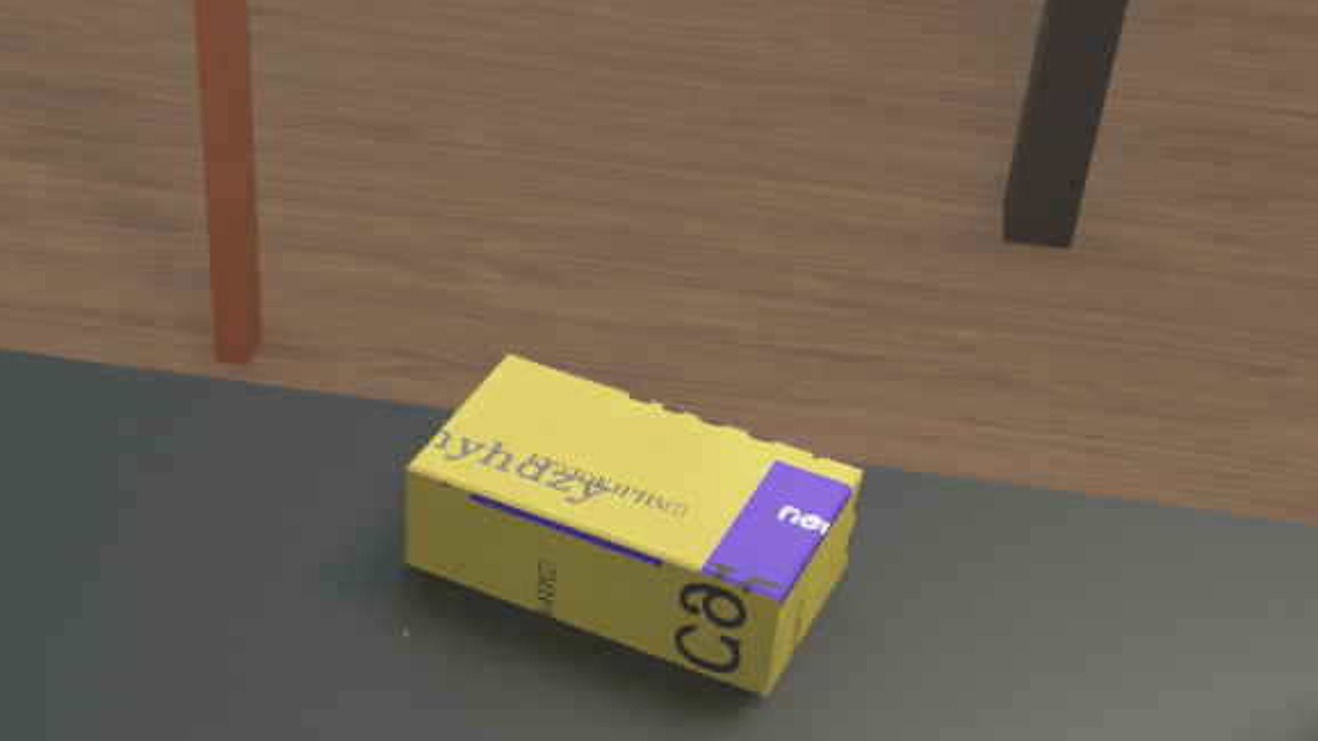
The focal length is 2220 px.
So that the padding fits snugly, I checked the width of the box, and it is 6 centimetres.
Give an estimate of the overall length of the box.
10.3 centimetres end to end.
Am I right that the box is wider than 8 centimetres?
no
